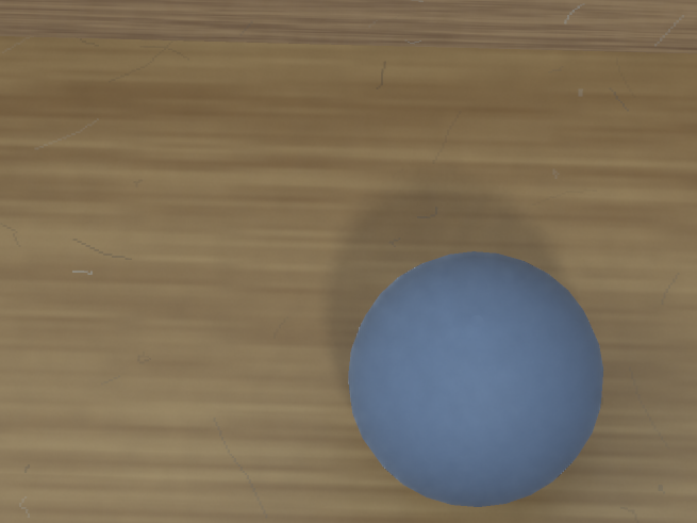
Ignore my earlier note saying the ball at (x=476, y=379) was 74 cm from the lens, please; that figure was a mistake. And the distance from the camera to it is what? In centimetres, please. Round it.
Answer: Around 90 cm.
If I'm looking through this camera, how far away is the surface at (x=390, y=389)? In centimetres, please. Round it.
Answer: Around 91 cm.
